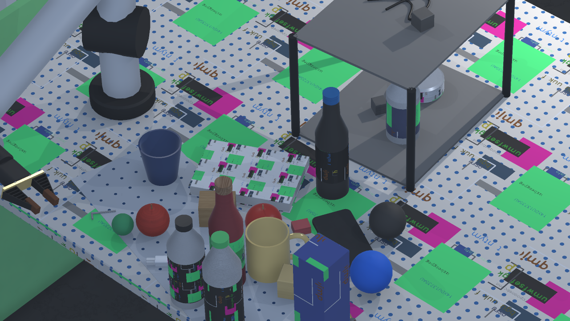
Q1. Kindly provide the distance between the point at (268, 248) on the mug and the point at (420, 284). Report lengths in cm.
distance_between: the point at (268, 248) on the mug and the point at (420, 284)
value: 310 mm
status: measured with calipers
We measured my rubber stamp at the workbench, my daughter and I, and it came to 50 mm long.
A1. It comes to 31 centimeters.

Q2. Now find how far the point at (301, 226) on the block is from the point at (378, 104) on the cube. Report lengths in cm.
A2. It comes to 39 centimeters.

